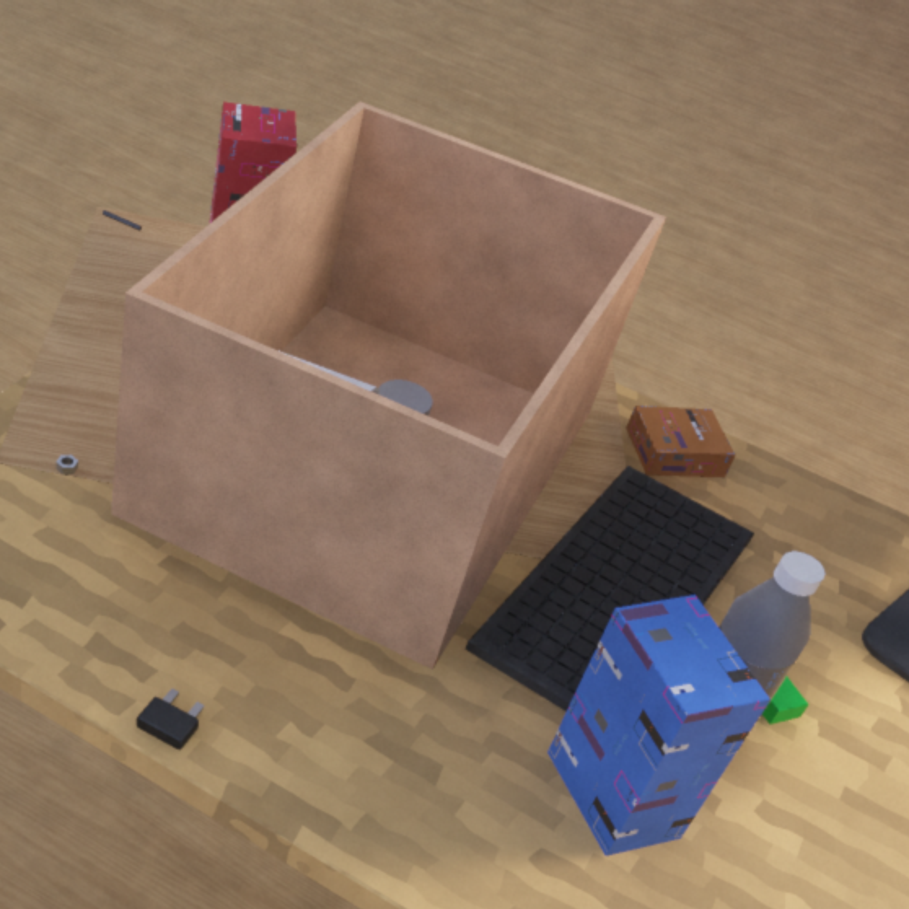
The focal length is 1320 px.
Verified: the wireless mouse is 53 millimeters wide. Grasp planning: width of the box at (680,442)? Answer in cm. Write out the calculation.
Distance from the camera ≈ 125.6 cm
Opposite edges: (630, 439), (728, 443)
Apparent span = √((728 - 630)² + (443 - 439)²) = 98 px
True span = distance from the camera × apparent span / focal length = 125.6 × 98 / 1320 = 9.3 cm
